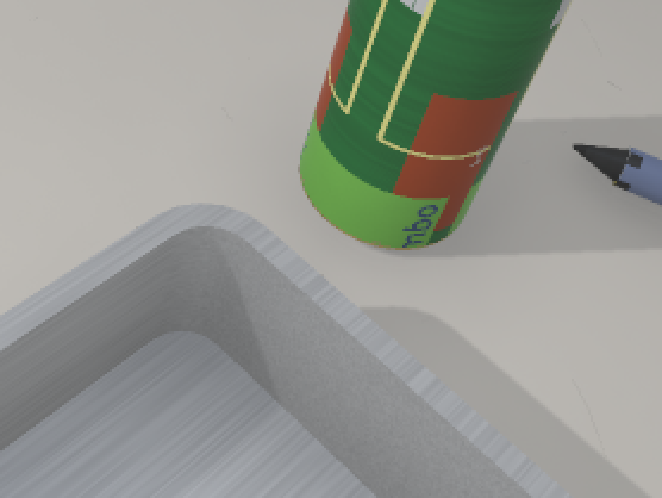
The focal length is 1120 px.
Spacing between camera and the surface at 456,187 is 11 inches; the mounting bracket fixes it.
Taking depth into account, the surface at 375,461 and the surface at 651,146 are 6.2 inches apart.
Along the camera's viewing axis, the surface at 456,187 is 11 inches out.
